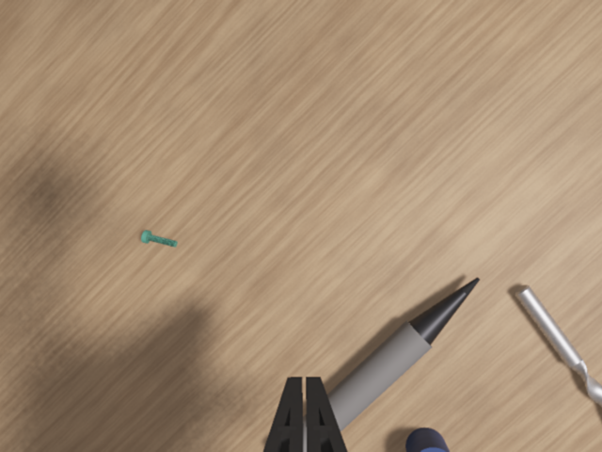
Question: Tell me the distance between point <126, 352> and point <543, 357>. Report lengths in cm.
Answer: 23.1

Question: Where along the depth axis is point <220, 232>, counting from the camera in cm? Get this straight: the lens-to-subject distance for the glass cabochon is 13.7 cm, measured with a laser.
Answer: 25.5

